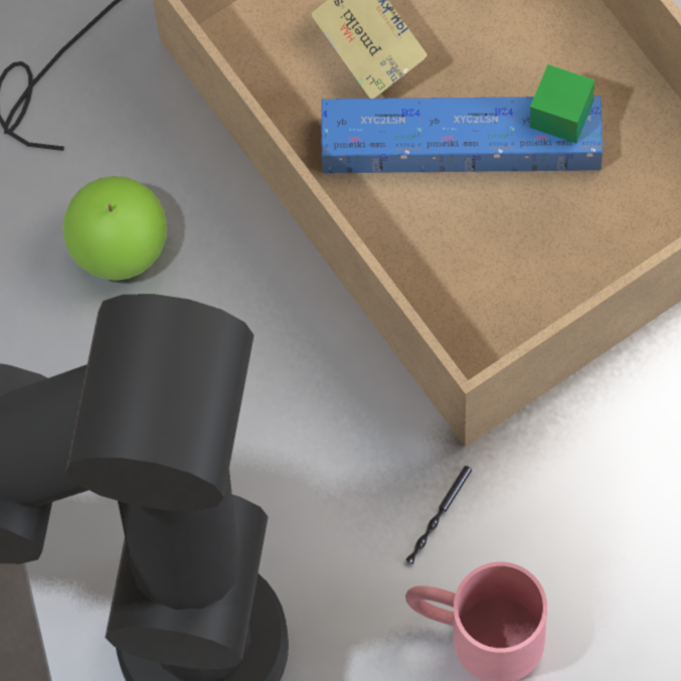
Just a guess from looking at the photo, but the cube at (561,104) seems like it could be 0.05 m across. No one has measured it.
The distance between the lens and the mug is 2.77 m.
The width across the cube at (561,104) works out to 0.04 m.
